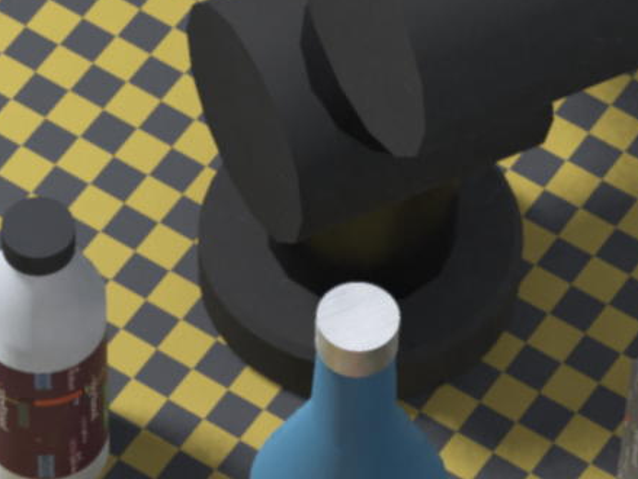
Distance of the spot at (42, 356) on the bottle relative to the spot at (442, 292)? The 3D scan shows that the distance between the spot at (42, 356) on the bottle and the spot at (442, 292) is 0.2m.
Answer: 0.2m
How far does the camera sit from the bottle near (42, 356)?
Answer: 2.11m
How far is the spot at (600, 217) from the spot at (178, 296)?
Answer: 0.19m
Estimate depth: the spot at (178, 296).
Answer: 2.26m
